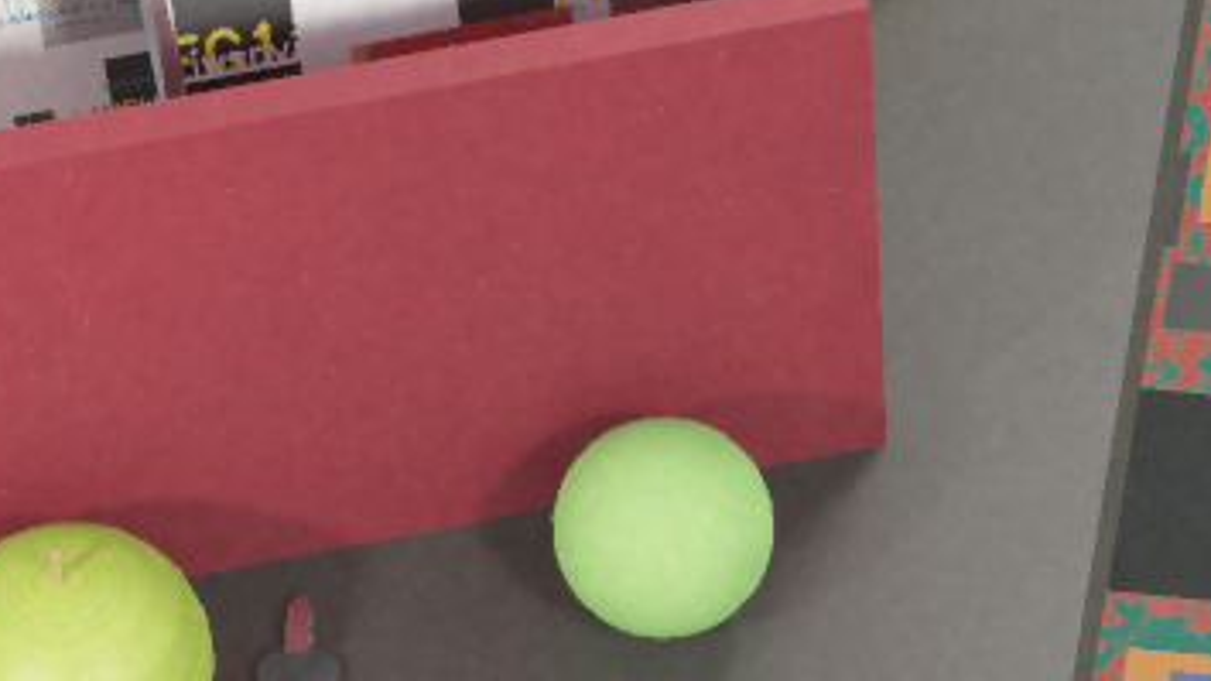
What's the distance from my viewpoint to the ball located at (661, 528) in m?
2.39 metres

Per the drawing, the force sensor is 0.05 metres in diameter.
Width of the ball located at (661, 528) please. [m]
0.06 metres

